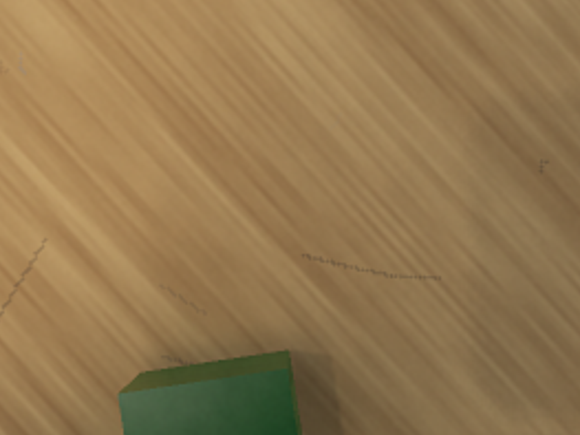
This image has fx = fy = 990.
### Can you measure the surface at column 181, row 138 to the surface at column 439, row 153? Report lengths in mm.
Around 38 millimetres.

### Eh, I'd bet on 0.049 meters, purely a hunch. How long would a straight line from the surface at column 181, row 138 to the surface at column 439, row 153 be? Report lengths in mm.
It comes to 38 millimetres.

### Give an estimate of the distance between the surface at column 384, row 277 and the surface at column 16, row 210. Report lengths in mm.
That's roughly 56 millimetres.

